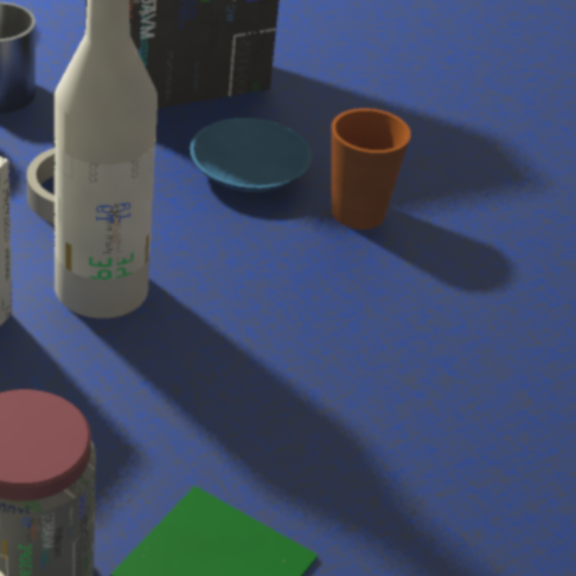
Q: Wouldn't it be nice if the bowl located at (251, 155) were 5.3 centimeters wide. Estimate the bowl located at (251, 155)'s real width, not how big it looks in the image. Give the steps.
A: Depth ≈ 134.7 cm
Edges: (191, 155), (310, 155)
Size in the image = 310 - 191 = 119 px
Focal length ≈ 1500 px
Actual size = depth × size in the image / focal length = 134.7 × 119 / 1500 = 10.7 cm
